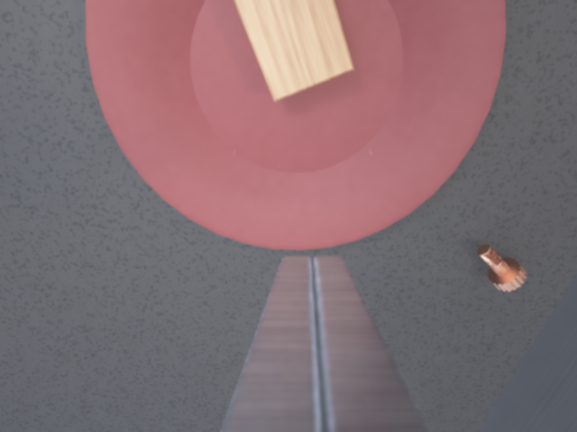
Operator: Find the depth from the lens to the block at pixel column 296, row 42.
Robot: Roughly 14.6 cm from the viewpoint.
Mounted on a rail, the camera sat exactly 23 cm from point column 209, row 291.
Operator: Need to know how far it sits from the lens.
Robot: Using the given value, 23 cm.
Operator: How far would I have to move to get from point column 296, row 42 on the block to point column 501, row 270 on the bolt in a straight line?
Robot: I get 16.5 cm.
